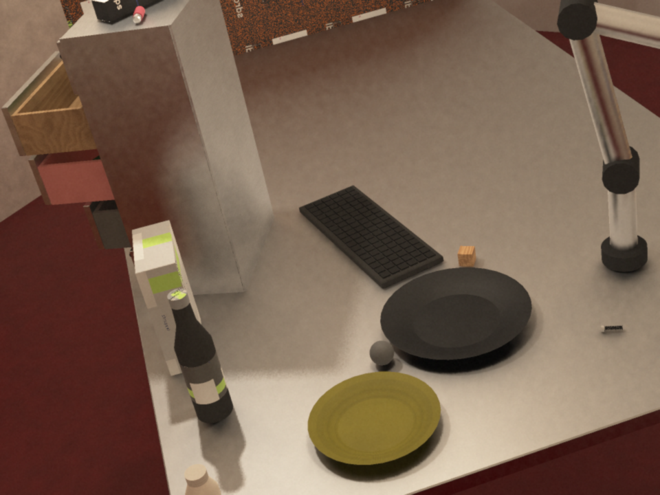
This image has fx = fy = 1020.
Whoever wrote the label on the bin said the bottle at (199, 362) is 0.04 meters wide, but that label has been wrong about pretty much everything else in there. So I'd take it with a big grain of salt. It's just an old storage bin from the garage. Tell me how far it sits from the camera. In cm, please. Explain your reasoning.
Physical span ≈ 5.8 cm
Edge pixels: (178, 361), (215, 349)
Span in pixels = sqrt((215 - 178)^2 + (361 - 349)^2) = 39 px
Distance from the camera = focal length * physical span / span in pixels = 1020 * 5.8 / 39 = 151.7 cm
